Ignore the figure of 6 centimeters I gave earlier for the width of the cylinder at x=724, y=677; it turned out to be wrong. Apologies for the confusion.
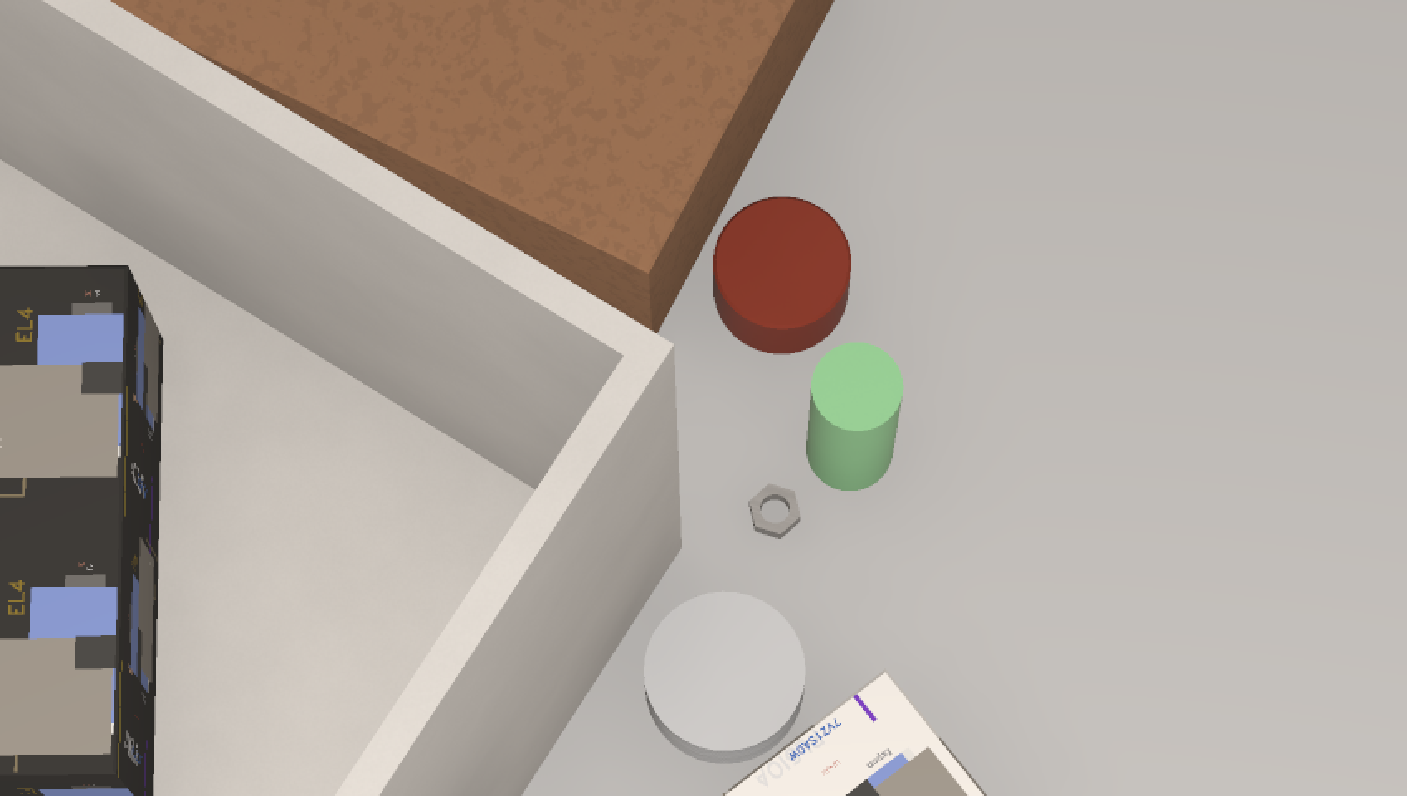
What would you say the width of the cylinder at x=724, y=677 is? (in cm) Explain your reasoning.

Distance from the camera ~ 120.8 cm
Endpoints: (644, 678), (803, 678)
Size in pixels = 803 - 644 = 159 px
Focal length ~ 4480 px
Actual size = distance from the camera * size in pixels / focal length = 120.8 * 159 / 4480 = 4.3 cm
